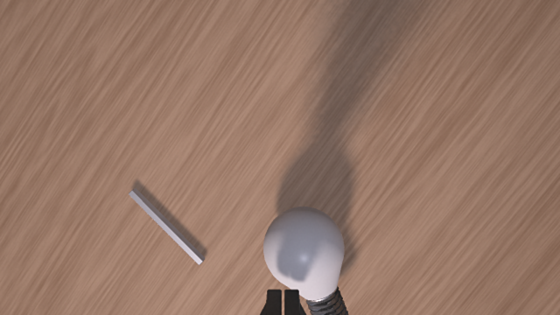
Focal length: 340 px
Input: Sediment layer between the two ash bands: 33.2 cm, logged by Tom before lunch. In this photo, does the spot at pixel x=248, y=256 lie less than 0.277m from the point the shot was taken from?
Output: yes
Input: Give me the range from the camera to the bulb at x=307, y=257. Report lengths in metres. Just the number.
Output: 0.138
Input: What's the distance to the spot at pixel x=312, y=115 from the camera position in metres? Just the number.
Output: 0.168
